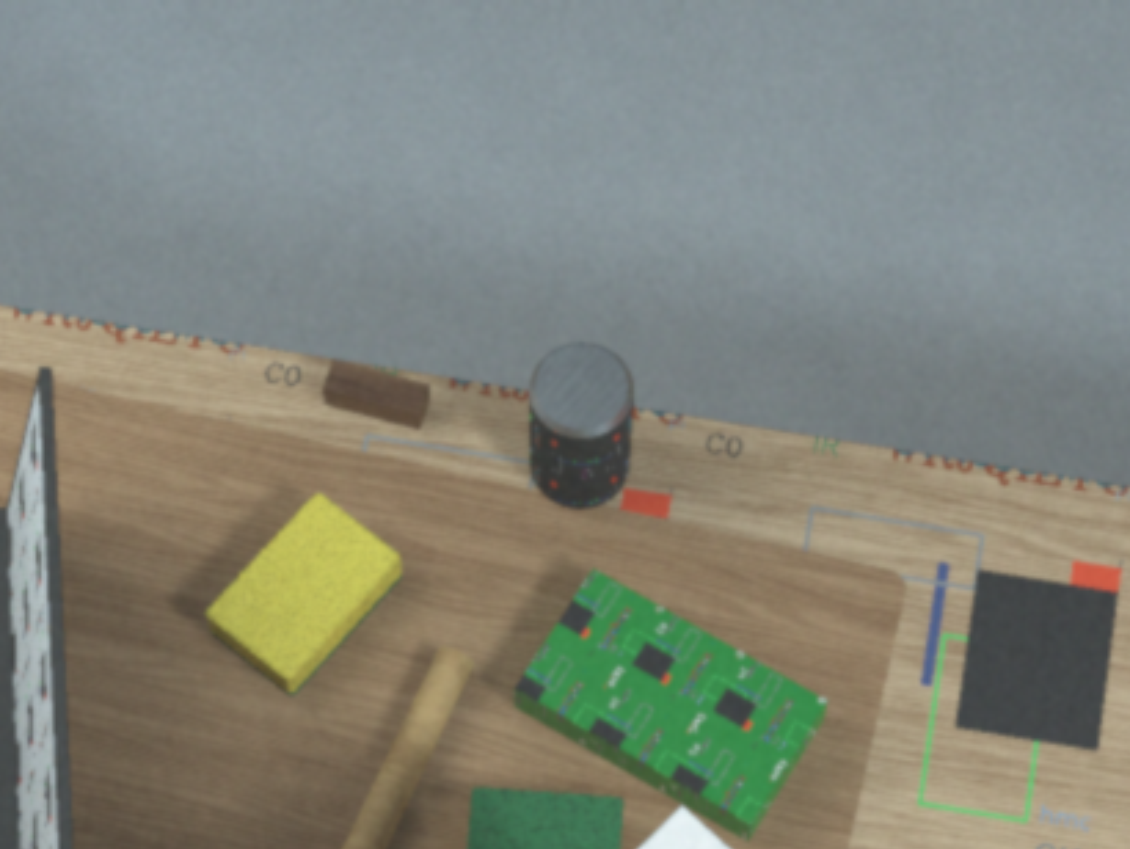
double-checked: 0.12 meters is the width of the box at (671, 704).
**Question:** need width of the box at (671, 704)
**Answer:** 0.12 meters

